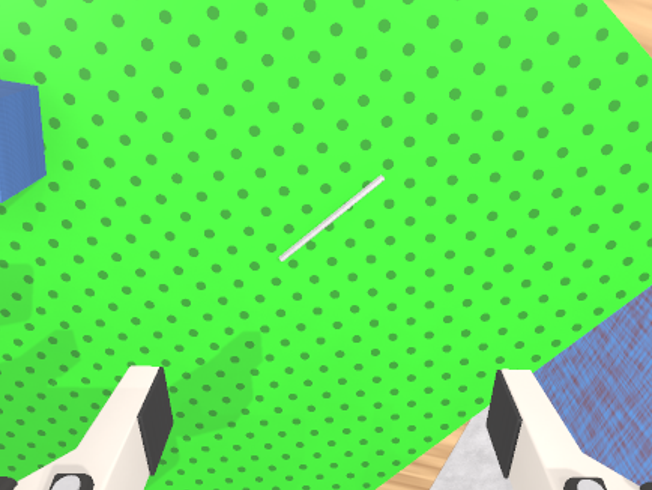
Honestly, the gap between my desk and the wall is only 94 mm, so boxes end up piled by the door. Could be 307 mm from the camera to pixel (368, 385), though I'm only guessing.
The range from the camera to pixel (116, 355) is 275 mm.
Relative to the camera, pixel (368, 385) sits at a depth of 281 mm.
